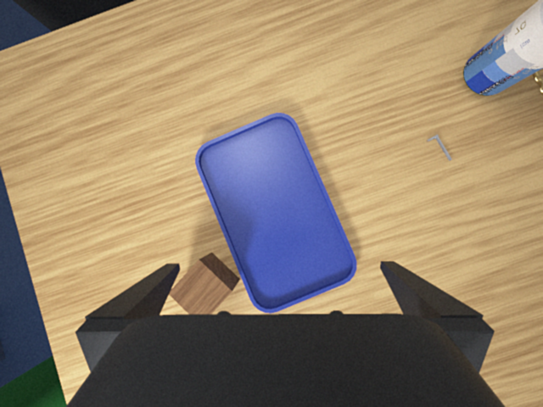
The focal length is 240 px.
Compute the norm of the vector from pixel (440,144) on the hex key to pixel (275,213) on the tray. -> ~0.209 m
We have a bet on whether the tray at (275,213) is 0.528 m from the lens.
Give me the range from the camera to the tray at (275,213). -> ~0.289 m
